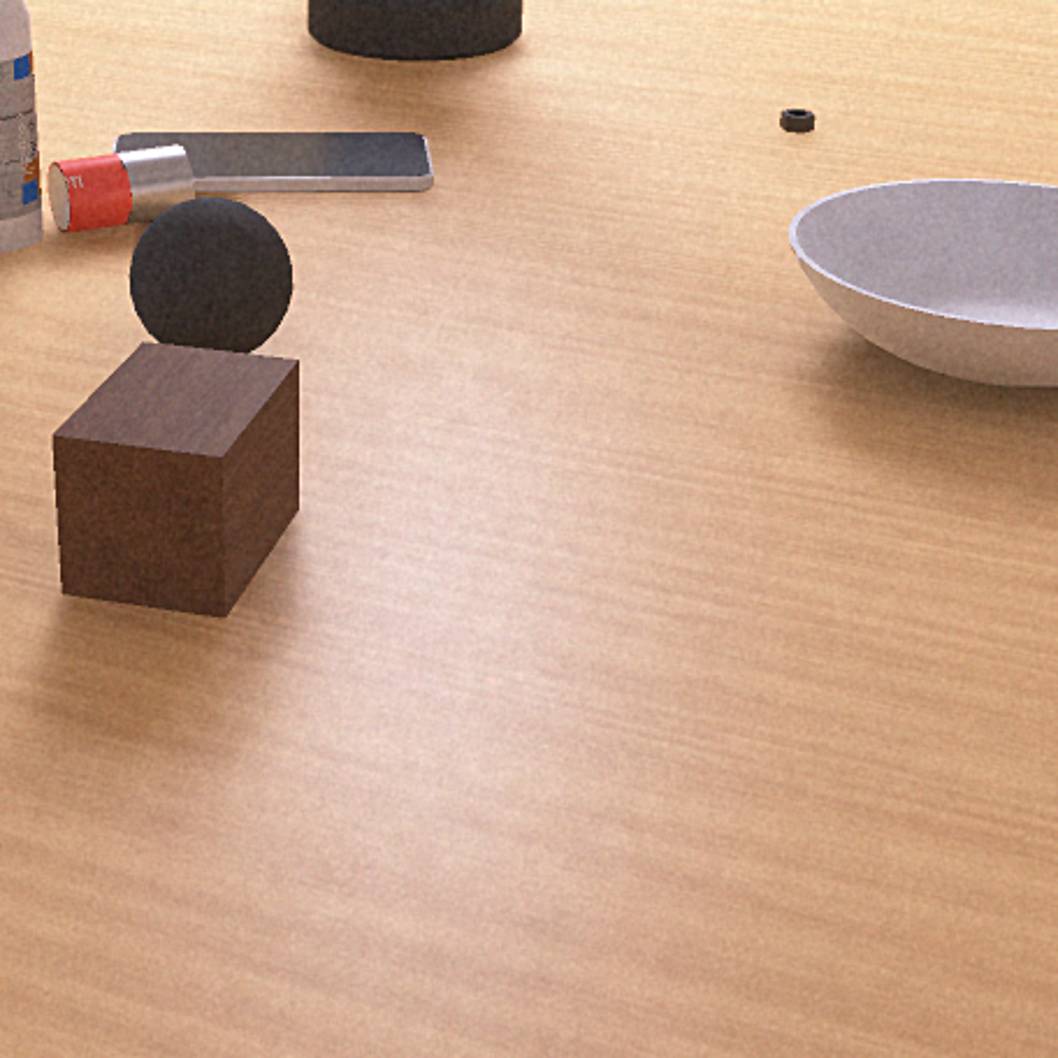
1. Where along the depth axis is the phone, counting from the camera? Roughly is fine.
Around 105 cm
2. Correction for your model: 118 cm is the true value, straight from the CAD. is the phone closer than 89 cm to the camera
No
